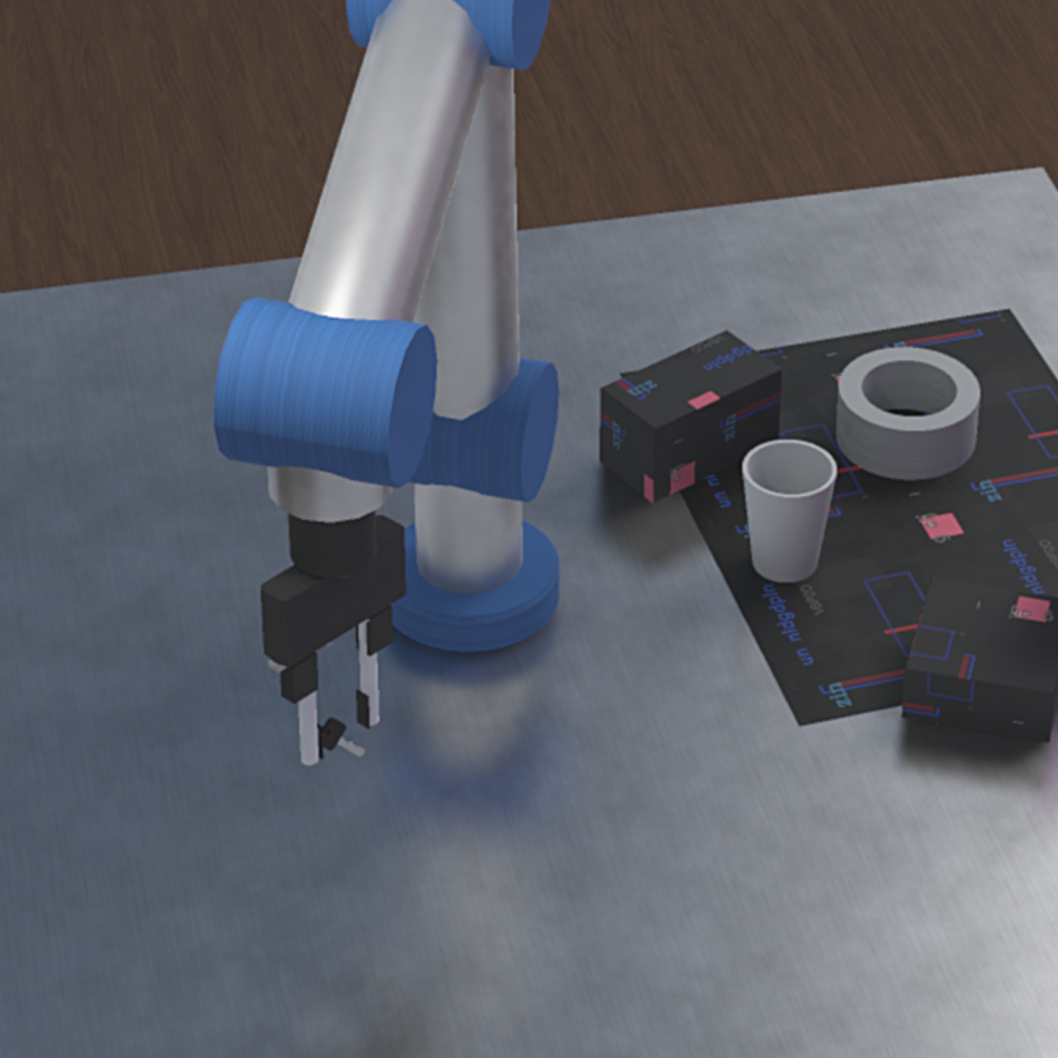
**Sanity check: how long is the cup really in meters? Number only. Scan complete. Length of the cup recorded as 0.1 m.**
0.1

